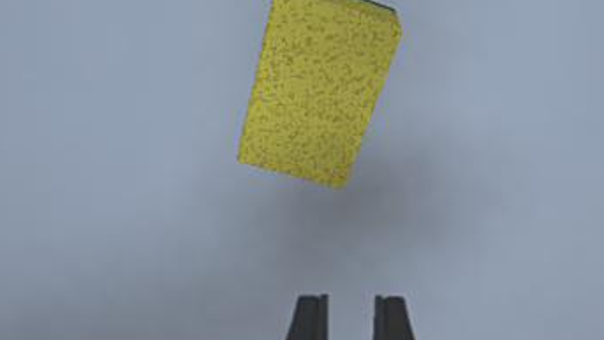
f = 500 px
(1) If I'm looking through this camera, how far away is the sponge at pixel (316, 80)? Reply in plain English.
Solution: 289 mm or so.
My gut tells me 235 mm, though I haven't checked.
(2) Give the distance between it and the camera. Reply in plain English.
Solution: It's roughly 289 mm from the lens.
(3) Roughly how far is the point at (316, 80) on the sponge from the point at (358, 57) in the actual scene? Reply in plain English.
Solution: Looks like 27 mm.
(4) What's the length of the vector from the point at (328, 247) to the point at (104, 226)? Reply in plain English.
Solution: About 172 mm apart.
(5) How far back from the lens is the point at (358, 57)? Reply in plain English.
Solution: 280 mm or so.
